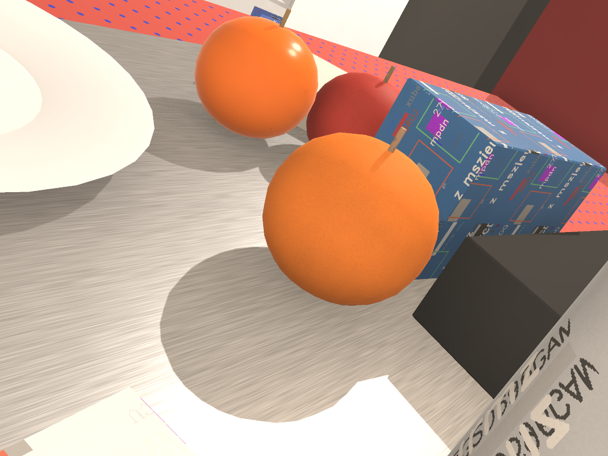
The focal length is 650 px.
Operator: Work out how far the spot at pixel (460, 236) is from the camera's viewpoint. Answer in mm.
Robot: 319
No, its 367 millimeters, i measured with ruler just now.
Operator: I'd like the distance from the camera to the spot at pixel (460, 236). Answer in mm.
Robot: 367
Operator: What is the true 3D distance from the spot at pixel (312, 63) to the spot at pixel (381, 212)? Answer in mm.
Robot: 174
